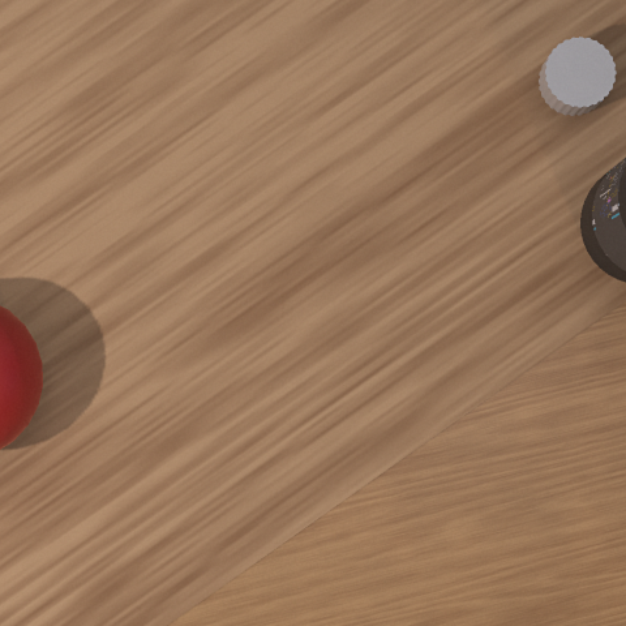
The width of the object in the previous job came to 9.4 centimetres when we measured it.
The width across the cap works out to 3.7 centimetres.
